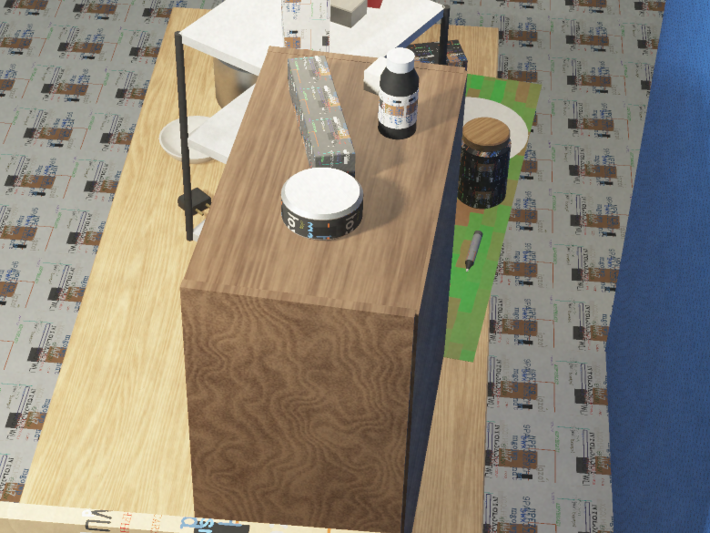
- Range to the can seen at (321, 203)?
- Roughly 167 cm from the viewpoint.
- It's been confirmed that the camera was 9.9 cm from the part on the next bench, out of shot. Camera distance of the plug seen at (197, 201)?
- 242 cm from the camera.
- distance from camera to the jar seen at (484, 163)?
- That's 239 cm.
